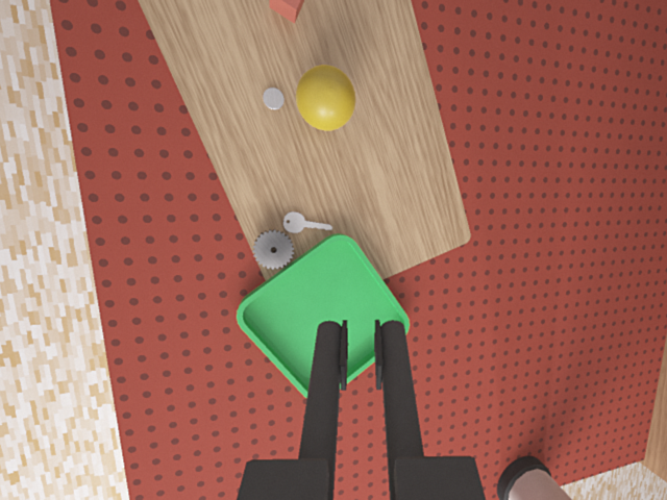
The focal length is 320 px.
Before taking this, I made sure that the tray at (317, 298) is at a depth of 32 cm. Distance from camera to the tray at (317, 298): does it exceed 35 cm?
No
